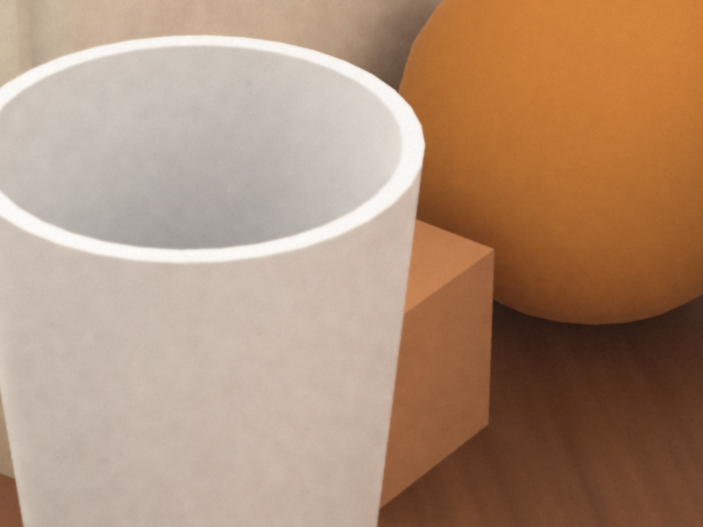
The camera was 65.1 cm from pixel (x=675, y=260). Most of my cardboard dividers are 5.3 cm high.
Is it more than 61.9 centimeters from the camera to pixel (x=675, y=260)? yes
